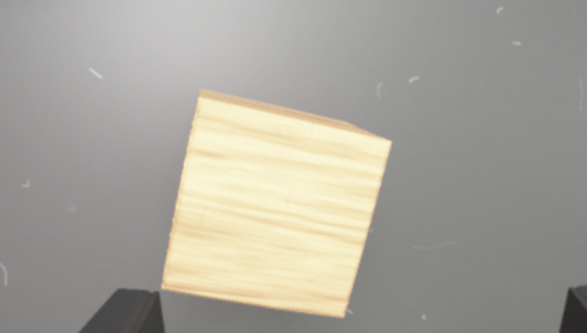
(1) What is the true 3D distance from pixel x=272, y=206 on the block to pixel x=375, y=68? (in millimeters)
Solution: 58
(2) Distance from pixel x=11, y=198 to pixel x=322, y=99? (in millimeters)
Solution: 90
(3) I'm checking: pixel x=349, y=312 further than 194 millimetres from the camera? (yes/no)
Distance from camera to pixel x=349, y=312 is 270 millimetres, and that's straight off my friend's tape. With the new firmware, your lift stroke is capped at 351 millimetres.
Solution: Yes.
